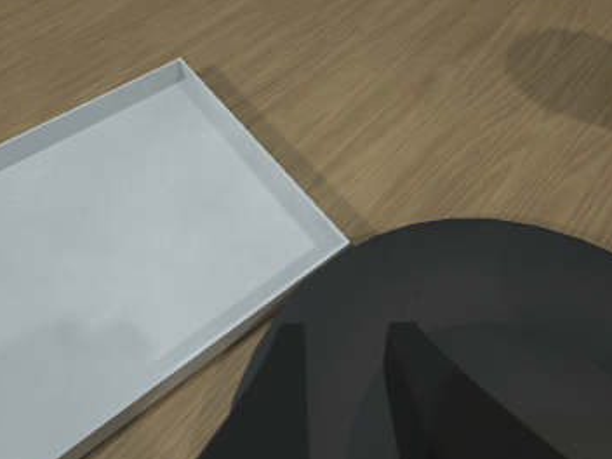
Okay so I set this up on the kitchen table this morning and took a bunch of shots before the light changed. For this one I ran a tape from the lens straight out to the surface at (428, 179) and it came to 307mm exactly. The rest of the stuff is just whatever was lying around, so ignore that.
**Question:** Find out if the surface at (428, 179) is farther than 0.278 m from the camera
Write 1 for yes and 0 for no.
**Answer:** 1

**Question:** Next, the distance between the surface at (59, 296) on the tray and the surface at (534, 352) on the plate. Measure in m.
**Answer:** 0.323 m

